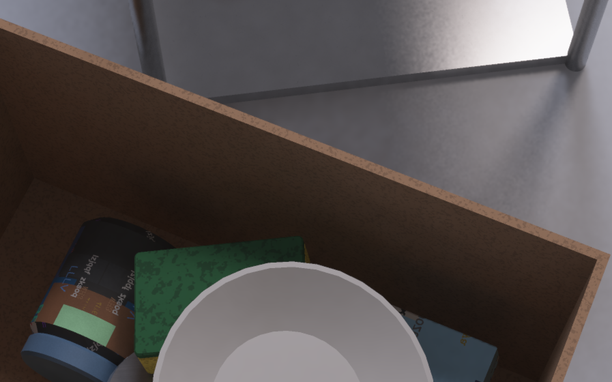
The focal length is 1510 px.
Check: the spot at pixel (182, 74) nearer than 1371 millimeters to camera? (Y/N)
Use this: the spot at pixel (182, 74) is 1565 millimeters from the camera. N
